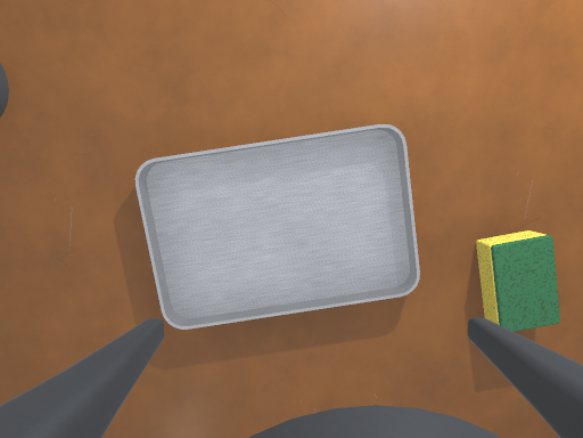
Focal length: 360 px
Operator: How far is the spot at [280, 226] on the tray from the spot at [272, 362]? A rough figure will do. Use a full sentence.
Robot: The direct distance between the spot at [280, 226] on the tray and the spot at [272, 362] works out to 0.15 m.
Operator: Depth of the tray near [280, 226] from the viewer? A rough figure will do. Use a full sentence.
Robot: The camera sees the tray near [280, 226] at a depth of 0.37 m.
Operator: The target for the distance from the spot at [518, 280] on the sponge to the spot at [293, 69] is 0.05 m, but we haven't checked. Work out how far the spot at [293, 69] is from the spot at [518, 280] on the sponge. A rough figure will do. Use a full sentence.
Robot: As the crow flies, the spot at [518, 280] on the sponge to the spot at [293, 69] is 0.3 m.
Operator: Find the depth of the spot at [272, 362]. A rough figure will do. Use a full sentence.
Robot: In camera coordinates, the spot at [272, 362] has a depth of 0.39 m.
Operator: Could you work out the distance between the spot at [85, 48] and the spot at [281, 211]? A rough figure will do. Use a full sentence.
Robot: The direct distance between the spot at [85, 48] and the spot at [281, 211] works out to 0.25 m.
